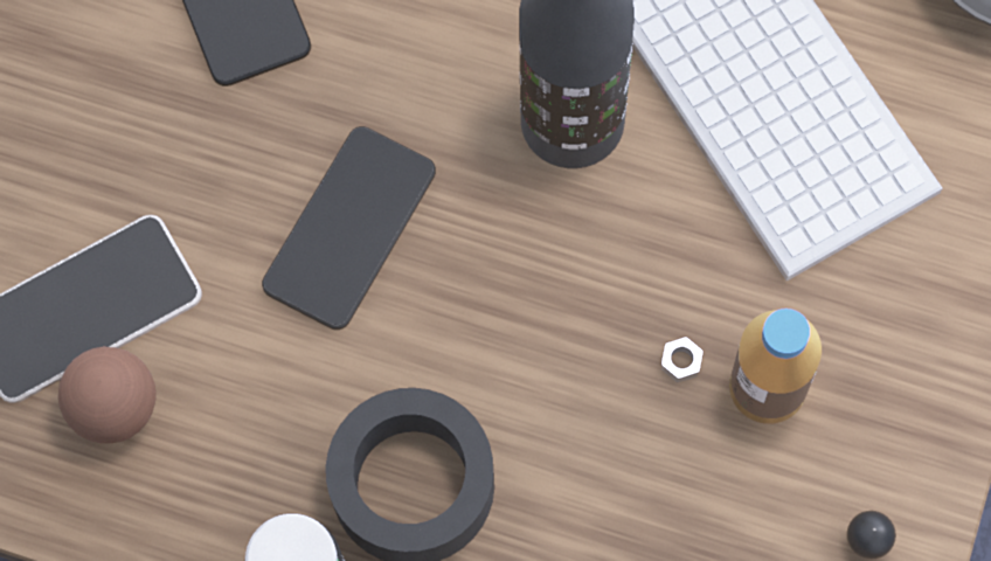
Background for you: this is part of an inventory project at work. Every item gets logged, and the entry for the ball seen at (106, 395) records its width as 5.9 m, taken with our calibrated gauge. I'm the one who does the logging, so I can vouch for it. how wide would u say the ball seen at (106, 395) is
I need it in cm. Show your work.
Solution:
5.9 m can't be right, so I'll go by the picture.
Distance ≈ 165.9 cm
Edge pixels: (59, 395), (156, 395)
Size in pixels = 156 − 59 = 97 px
Focal length ≈ 2430 px
Physical size = distance × size in pixels / focal length = 165.9 × 97 / 2430 = 6.6 cm
